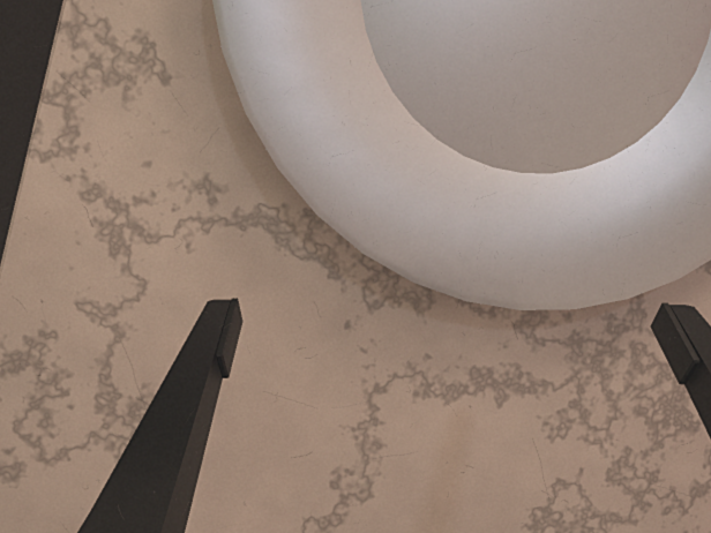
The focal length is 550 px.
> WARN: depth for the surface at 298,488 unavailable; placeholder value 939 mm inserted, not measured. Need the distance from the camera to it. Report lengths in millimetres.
233 mm
